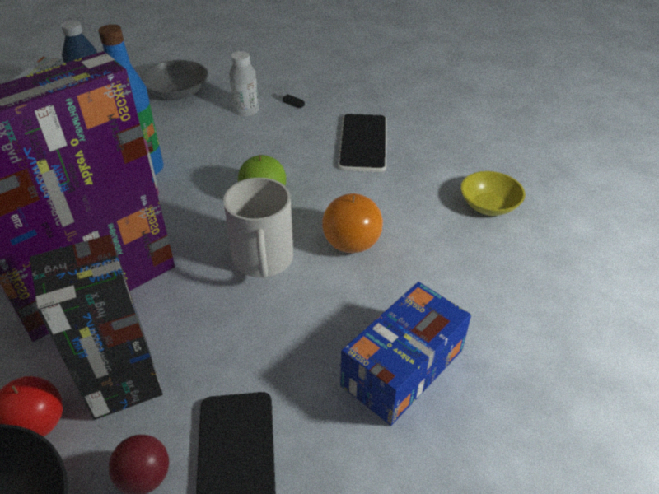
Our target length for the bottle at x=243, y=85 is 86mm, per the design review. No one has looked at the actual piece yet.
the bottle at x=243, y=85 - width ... 44mm
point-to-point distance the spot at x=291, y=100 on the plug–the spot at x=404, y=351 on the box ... 624mm
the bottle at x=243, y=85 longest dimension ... 110mm
